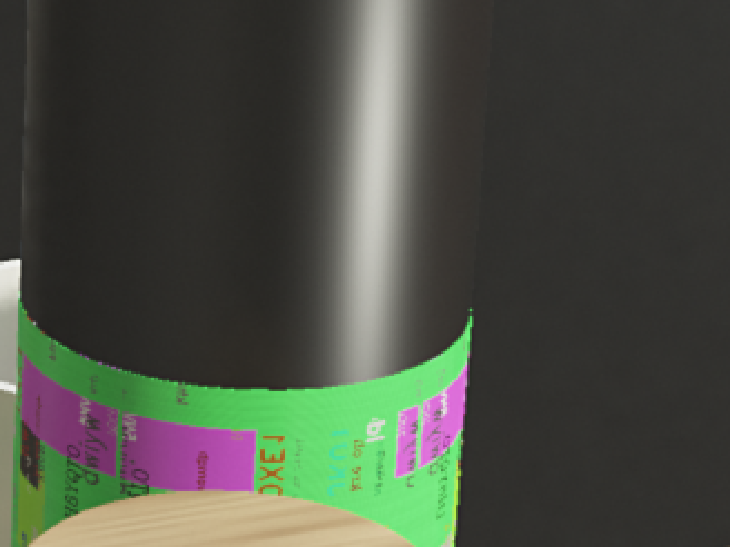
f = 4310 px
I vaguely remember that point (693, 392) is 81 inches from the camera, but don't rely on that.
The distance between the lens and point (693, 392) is 61.9 inches.
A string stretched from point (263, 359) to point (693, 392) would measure 31.1 inches.
